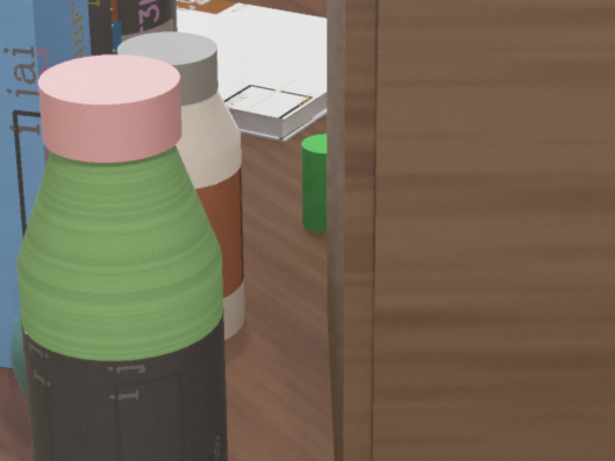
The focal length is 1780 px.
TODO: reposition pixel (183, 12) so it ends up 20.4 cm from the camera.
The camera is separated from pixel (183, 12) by 82.4 cm.
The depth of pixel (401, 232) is 37.6 cm.
